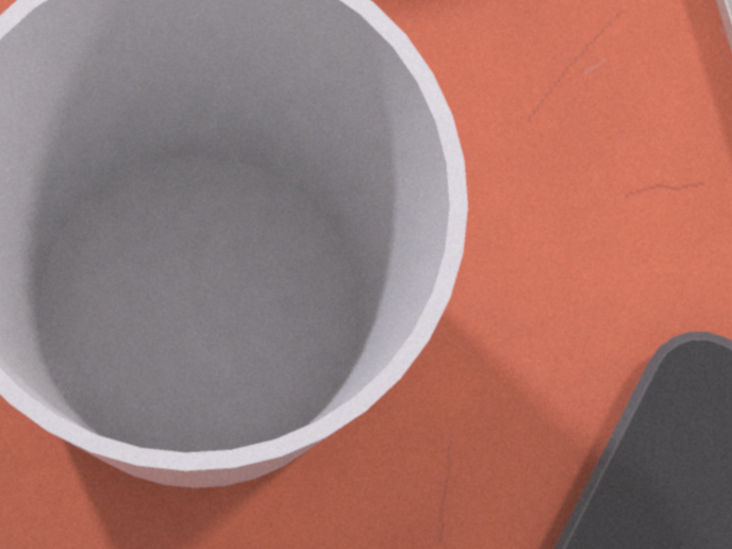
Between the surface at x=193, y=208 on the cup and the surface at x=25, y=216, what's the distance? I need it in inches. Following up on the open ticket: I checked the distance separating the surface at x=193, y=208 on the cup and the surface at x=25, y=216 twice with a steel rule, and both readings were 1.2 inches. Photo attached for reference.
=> 1.2
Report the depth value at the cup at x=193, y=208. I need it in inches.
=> 29.3
